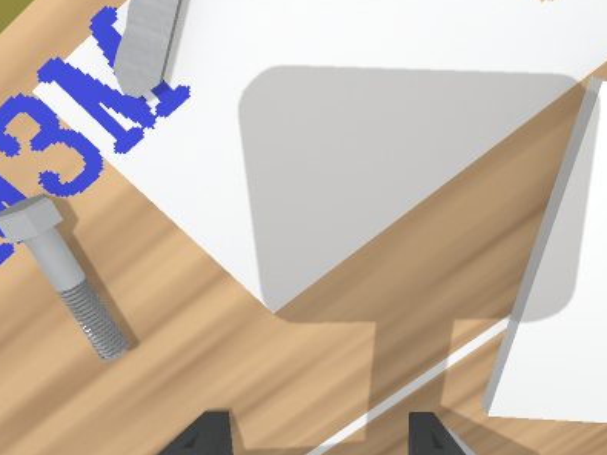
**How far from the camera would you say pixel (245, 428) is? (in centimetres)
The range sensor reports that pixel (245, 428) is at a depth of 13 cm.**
13 cm

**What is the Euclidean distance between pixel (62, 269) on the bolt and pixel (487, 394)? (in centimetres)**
9.6 cm

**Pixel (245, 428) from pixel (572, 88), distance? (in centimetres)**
10.3 cm

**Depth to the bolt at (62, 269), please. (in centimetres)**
10.5 cm

